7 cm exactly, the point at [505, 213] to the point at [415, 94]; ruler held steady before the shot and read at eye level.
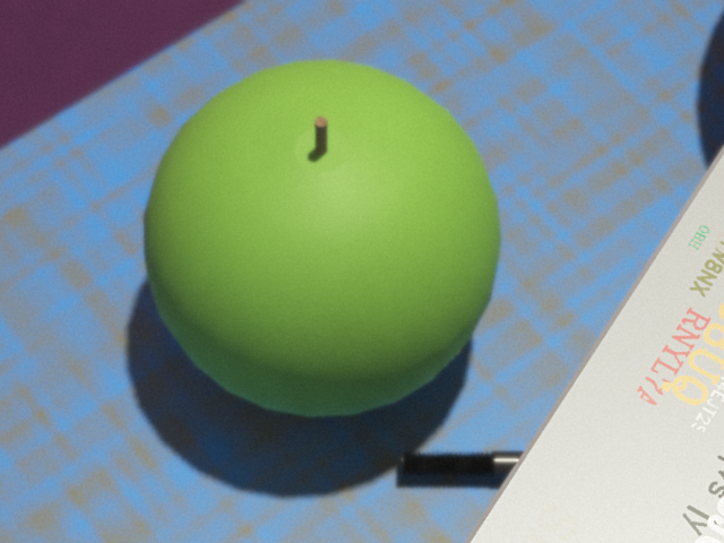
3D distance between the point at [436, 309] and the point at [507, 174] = 9.1 cm
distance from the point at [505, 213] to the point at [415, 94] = 7 cm
